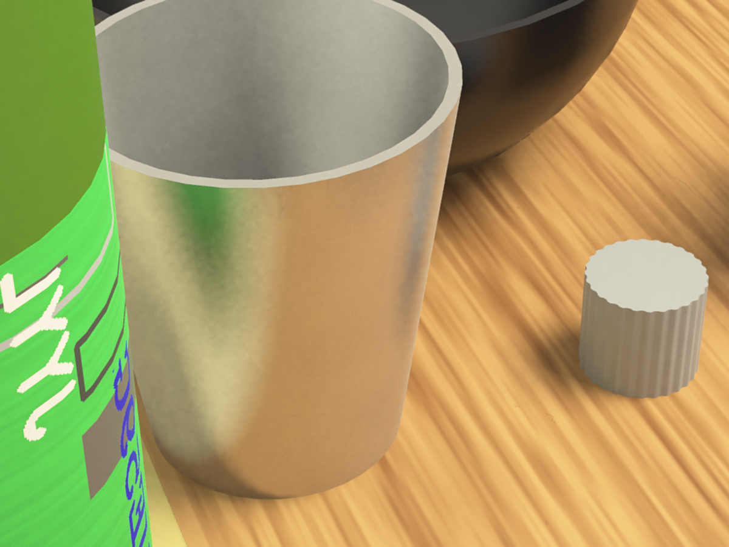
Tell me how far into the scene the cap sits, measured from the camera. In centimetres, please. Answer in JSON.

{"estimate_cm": 46.5}

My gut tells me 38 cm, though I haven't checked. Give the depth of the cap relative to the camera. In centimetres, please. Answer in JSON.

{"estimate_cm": 46.5}

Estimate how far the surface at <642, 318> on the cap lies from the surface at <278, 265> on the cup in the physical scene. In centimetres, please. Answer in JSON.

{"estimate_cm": 11.1}

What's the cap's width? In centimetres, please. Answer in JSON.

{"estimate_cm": 3.1}

